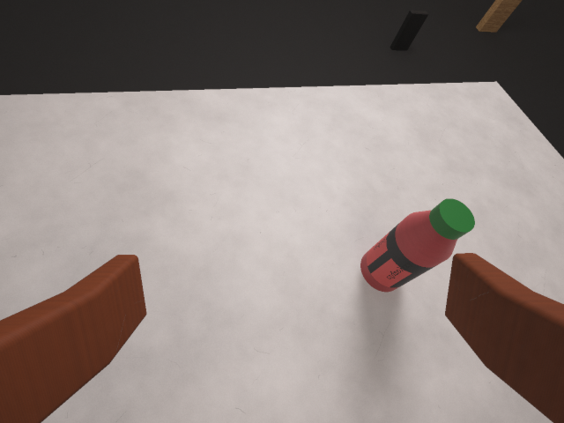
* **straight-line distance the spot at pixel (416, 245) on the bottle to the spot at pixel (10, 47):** 199 centimetres
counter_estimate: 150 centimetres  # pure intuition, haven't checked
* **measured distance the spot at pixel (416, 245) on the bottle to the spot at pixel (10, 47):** 199 centimetres
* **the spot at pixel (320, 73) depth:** 192 centimetres
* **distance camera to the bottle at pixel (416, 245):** 27 centimetres
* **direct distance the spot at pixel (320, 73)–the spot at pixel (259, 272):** 184 centimetres
